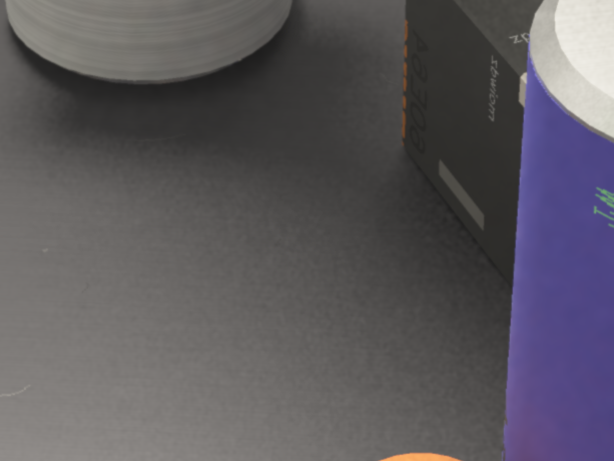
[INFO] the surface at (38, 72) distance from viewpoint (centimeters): 61
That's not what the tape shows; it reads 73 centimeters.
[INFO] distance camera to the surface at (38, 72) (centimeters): 73
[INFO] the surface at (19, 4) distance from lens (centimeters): 72.6
